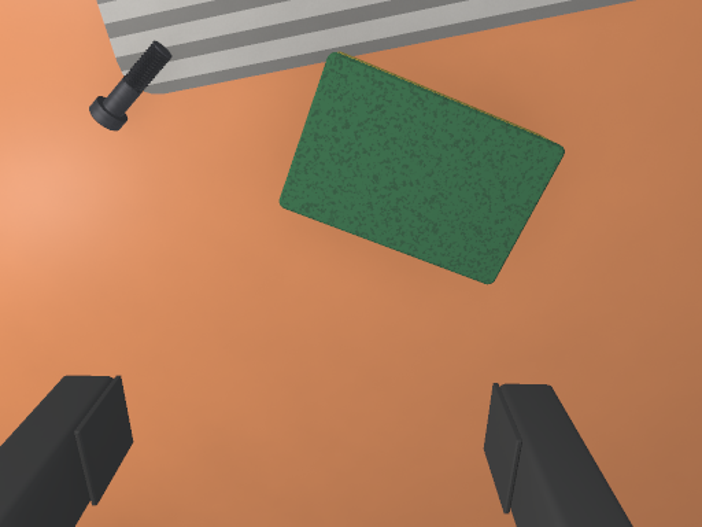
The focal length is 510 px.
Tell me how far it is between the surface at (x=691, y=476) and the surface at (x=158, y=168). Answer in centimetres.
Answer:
36.5 centimetres
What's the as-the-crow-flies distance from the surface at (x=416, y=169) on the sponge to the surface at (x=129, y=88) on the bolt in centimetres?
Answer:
13.3 centimetres
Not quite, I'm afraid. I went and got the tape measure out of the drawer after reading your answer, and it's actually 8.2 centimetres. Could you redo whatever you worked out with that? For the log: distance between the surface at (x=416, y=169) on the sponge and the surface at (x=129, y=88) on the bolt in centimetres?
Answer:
8.2 centimetres
